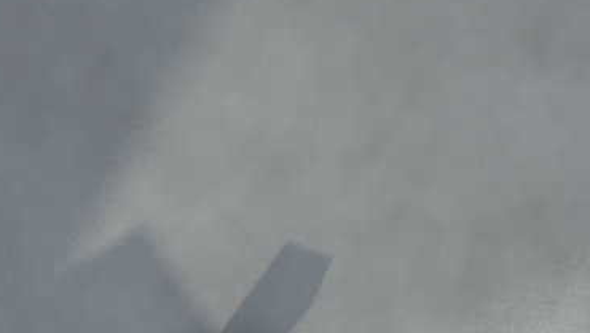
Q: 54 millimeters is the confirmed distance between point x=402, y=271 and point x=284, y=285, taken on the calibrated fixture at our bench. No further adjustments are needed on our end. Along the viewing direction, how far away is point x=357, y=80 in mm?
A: ~288 millimeters.
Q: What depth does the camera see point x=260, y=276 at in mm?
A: ~294 millimeters.
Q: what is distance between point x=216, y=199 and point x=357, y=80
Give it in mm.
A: ~76 millimeters.
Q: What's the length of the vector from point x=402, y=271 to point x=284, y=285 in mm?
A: 54 millimeters.
